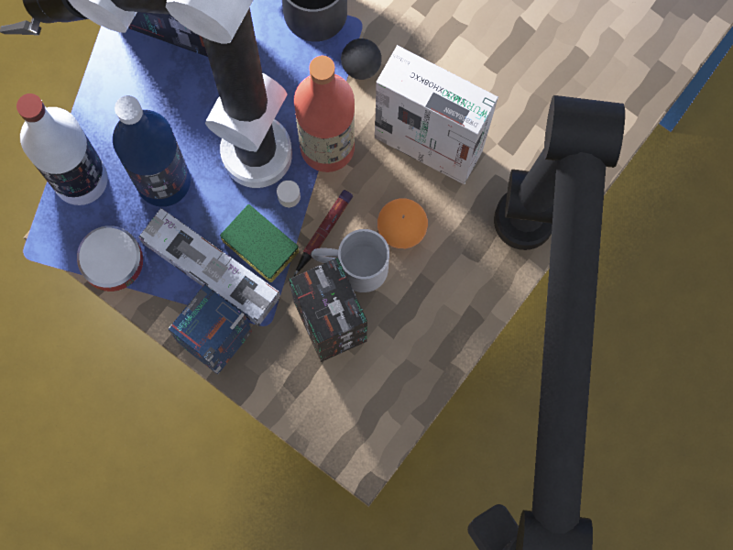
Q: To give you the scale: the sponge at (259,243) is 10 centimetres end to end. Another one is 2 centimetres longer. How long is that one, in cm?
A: 12 centimetres
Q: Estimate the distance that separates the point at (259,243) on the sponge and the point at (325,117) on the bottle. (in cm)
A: roughly 24 centimetres
